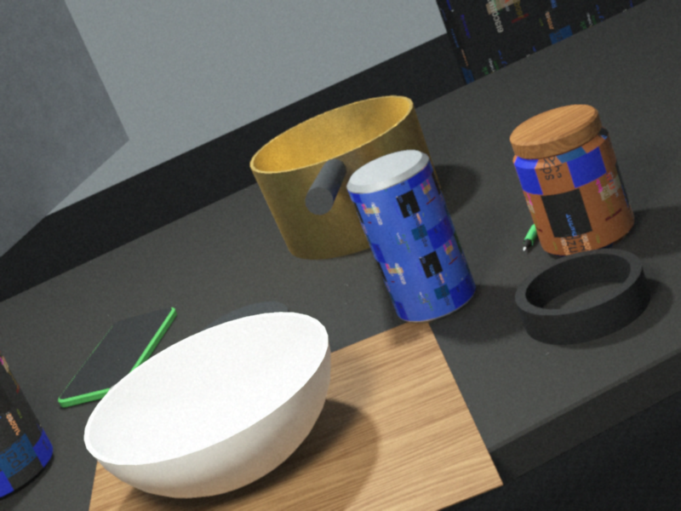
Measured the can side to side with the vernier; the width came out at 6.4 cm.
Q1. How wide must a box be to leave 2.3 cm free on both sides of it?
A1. Going by the figure you gave, it's 11 cm.

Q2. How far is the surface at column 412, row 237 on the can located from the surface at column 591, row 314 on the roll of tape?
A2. 15.3 cm

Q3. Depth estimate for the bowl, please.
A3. The camera is 85.9 cm from the bowl.

